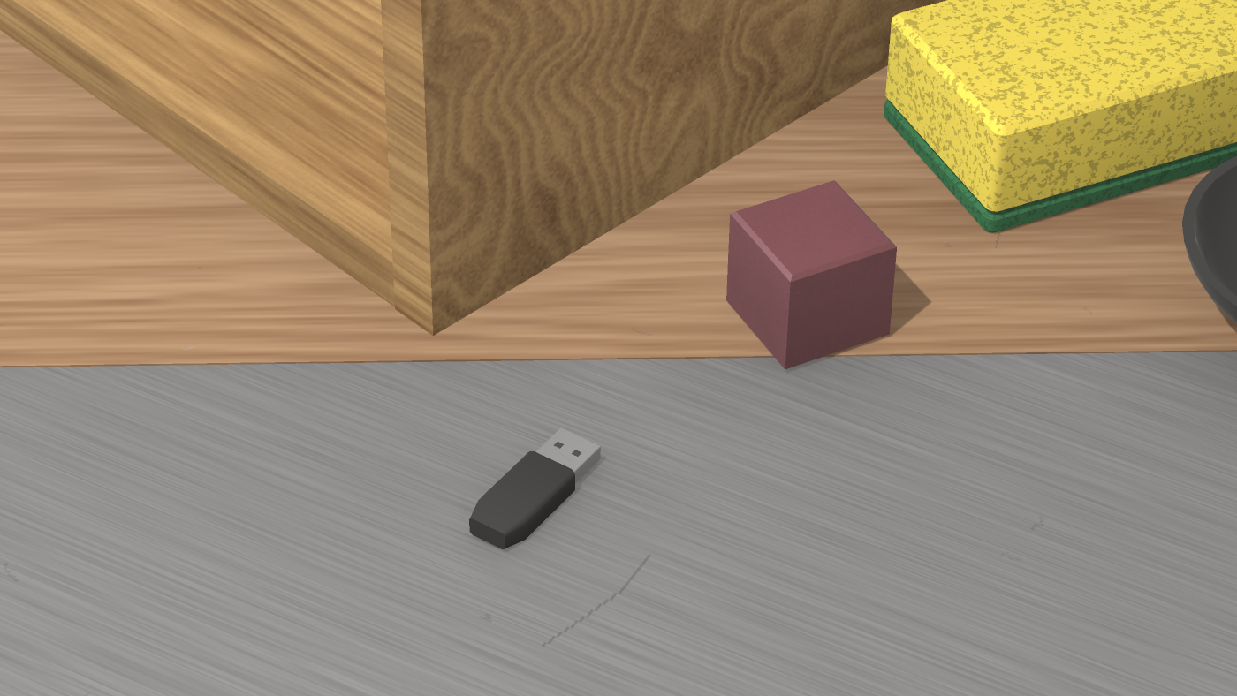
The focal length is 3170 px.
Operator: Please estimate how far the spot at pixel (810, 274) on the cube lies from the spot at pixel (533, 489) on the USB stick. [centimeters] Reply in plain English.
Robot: As the crow flies, the spot at pixel (810, 274) on the cube to the spot at pixel (533, 489) on the USB stick is 9 centimetres.
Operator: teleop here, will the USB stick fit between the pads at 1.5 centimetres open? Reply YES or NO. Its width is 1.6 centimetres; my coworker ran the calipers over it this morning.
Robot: NO.
